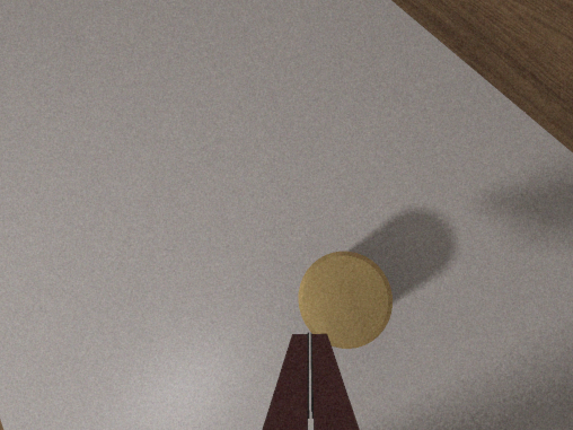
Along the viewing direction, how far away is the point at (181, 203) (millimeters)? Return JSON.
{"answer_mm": 387}

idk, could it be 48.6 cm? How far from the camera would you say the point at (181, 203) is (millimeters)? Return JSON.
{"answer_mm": 387}

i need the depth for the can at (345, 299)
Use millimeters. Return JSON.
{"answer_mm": 207}

